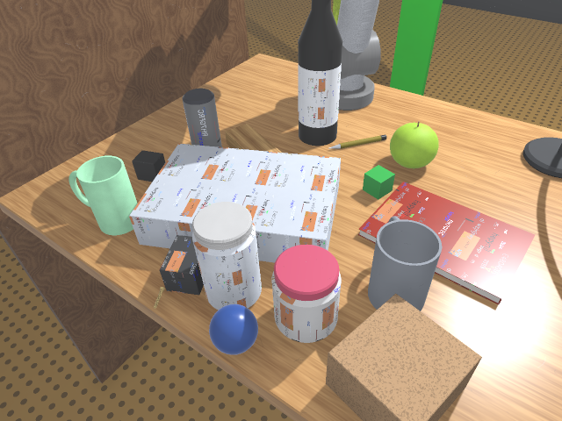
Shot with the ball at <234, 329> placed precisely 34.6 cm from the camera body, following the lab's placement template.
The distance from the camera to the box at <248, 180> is 48.2 cm.
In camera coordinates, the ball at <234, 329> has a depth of 34.6 cm.
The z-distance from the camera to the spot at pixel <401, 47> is 163.4 cm.
